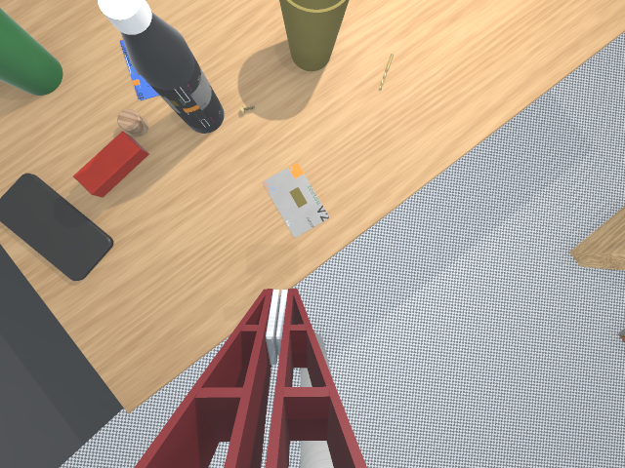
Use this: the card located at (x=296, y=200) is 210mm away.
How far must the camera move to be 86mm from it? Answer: 124mm
